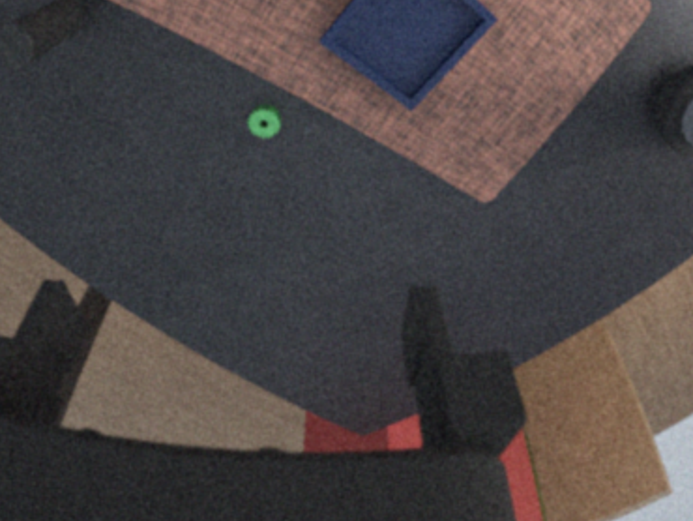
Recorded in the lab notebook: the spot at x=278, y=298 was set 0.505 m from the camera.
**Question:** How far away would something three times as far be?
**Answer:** 1.515 m.

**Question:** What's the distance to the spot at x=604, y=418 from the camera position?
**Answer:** 1.764 m.

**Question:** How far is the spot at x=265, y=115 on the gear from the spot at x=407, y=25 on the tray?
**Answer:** 0.13 m.

